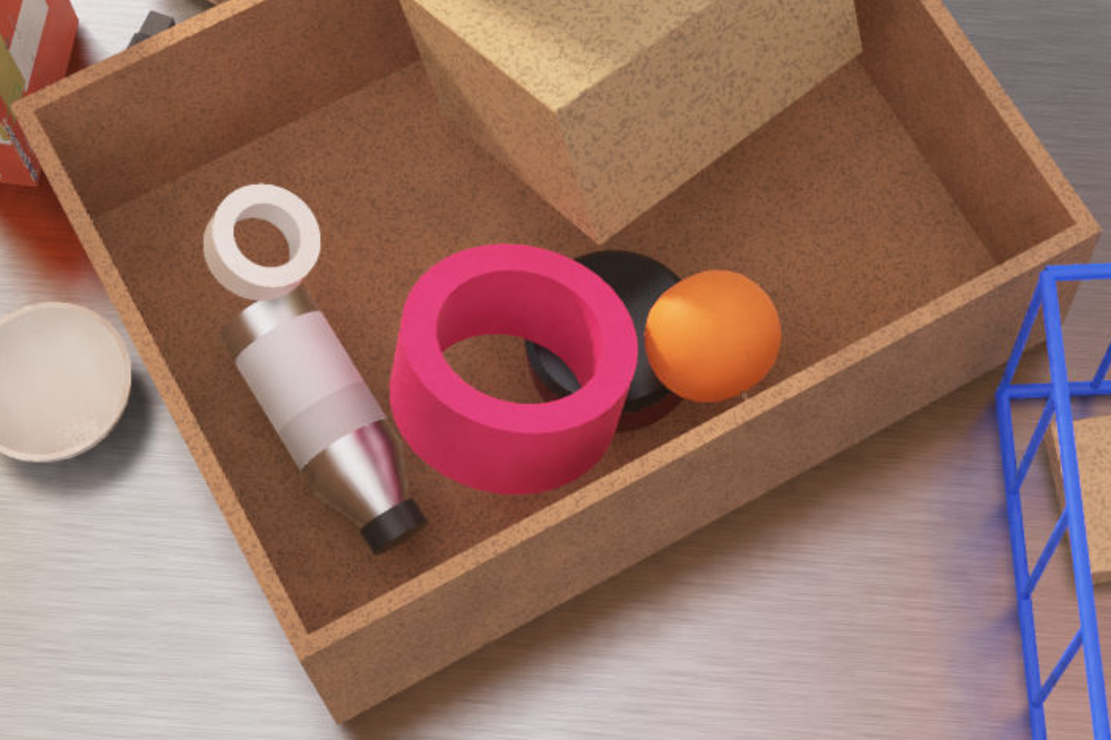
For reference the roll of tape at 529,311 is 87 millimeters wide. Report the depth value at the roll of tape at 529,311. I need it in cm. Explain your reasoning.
True size ≈ 8.7 cm, as given
Endpoints: (396, 346), (626, 392)
Size in pixels = √((626 − 396)² + (392 − 346)²) = 235 px
Focal length ≈ 2300 px
Depth = focal length × true size ÷ size in pixels = 2300 × 8.7 ÷ 235 = 85.1 cm
